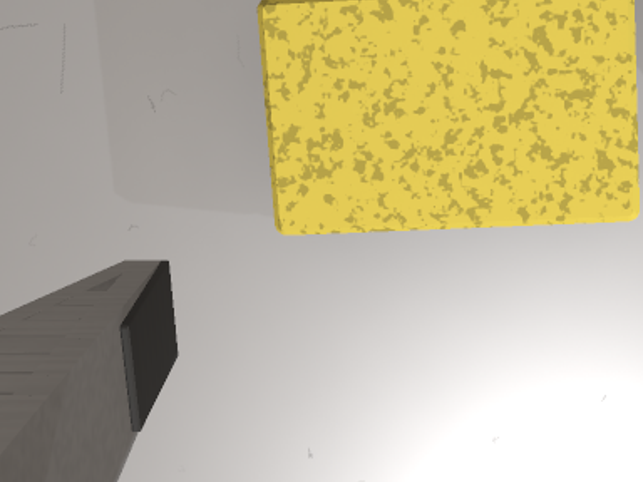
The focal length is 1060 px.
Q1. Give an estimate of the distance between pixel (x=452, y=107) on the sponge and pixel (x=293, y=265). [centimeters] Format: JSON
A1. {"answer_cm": 7.6}

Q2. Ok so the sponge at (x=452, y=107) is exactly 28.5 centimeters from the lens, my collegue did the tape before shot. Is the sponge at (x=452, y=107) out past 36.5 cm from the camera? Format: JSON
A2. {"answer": false}

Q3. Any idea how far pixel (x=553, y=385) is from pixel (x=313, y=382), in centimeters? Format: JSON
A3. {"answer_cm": 7.5}

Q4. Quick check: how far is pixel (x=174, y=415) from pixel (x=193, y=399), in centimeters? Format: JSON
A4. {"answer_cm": 0.8}

